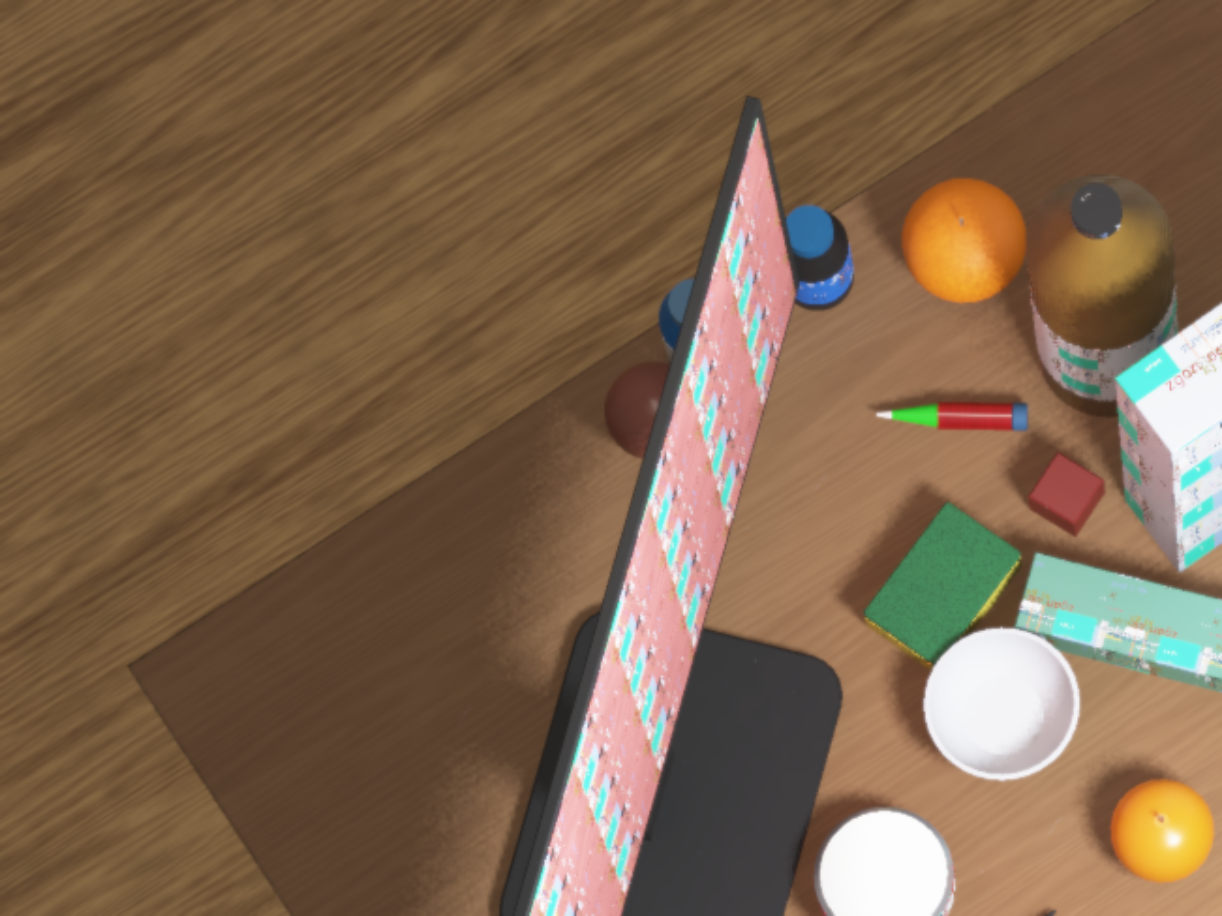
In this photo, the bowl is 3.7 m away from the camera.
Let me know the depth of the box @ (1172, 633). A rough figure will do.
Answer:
3.7 m.
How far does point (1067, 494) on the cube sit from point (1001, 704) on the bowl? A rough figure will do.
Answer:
0.1 m.
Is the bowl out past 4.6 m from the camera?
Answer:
No.
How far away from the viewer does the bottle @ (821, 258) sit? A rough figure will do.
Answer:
3.7 m.
